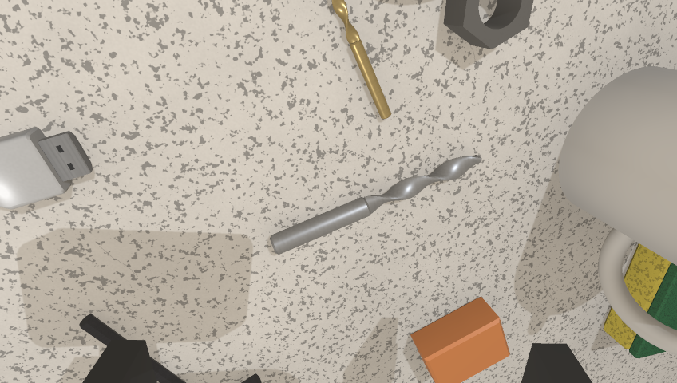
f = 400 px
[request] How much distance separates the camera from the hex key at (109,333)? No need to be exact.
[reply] 6 inches.
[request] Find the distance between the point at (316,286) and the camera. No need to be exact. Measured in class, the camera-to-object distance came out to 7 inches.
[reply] 7 inches.
